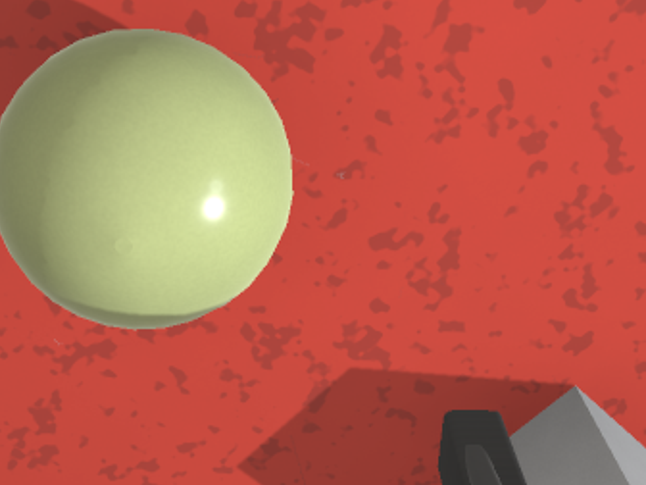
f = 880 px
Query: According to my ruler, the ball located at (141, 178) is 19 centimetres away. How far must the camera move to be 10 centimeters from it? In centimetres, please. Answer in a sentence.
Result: That comes to 9 centimeters.
